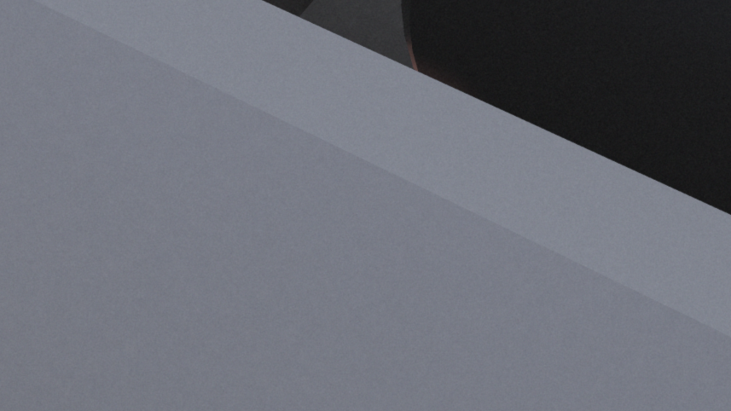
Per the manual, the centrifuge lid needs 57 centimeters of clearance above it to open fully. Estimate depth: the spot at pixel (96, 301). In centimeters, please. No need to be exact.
Roughly 19 centimeters
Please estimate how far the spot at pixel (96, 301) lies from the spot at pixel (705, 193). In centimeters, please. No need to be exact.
Roughly 12 centimeters
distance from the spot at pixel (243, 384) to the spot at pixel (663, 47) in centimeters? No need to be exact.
Roughly 10 centimeters
